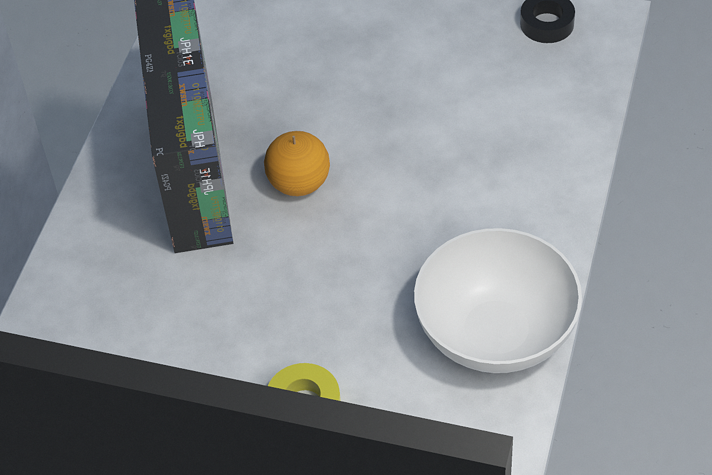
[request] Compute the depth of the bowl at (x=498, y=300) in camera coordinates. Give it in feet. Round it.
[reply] ~5ft.
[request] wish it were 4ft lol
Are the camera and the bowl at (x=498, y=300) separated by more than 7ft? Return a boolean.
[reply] False
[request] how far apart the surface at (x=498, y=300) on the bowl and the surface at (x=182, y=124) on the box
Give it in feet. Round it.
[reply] ~1ft.
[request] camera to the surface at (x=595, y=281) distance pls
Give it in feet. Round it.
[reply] ~8ft.
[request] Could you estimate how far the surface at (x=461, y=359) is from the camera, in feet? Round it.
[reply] ~5ft.
